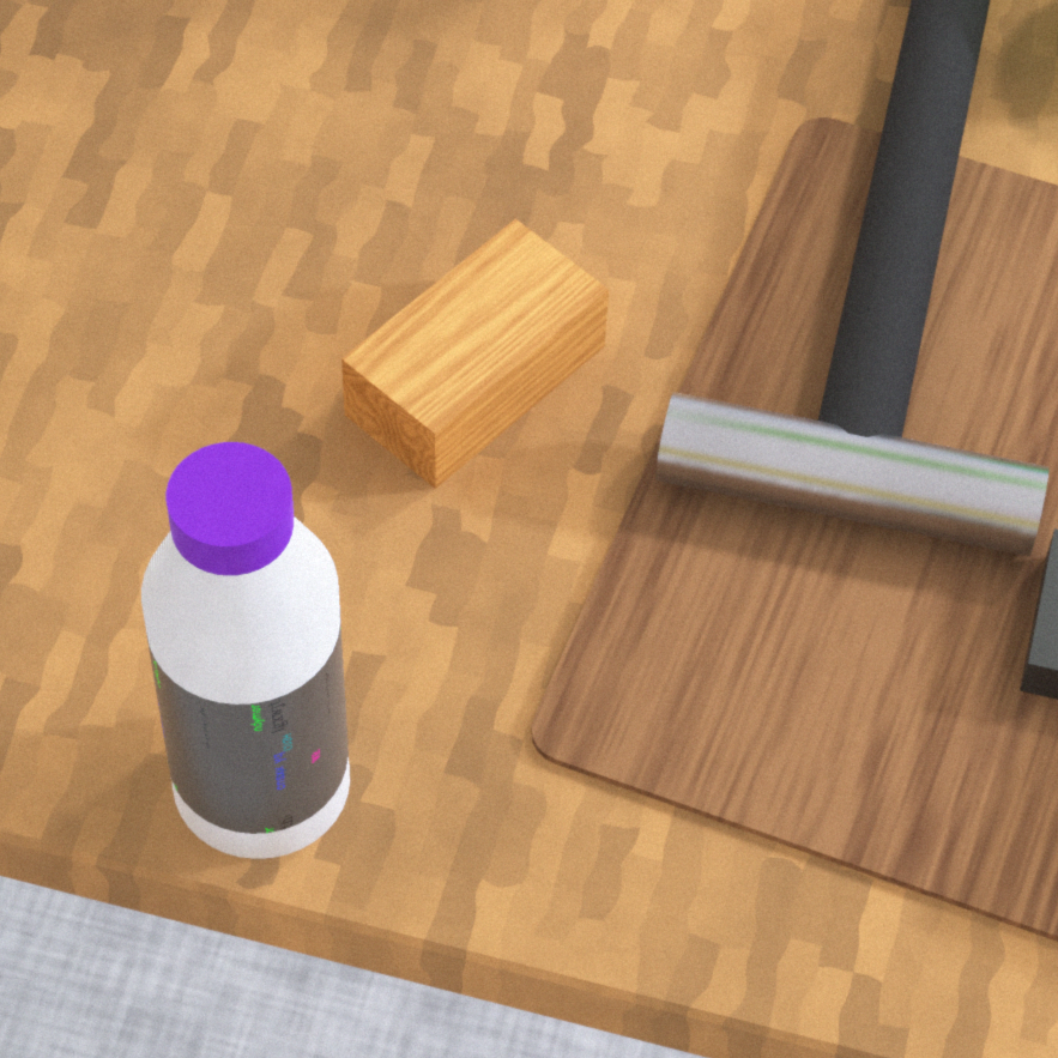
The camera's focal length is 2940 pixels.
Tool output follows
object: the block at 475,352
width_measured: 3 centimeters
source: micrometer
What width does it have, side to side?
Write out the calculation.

Actual size = 3.0 cm (your figure)
Answer: 3.0 cm
